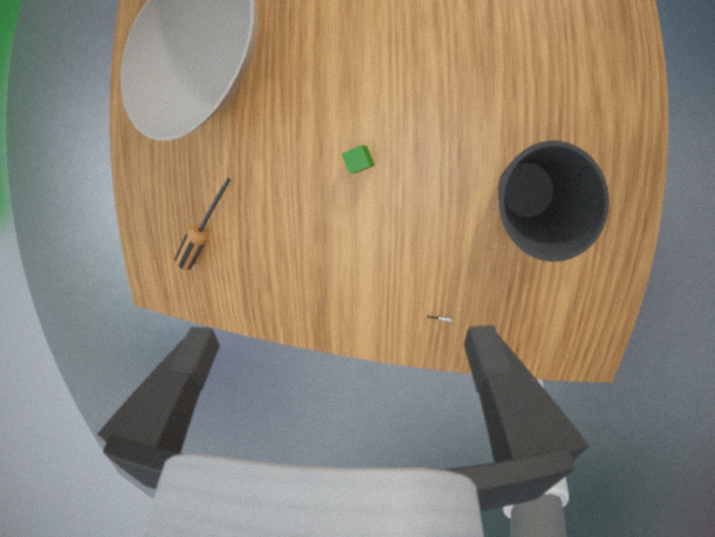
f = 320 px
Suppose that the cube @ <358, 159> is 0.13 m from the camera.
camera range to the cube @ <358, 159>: 0.13 m
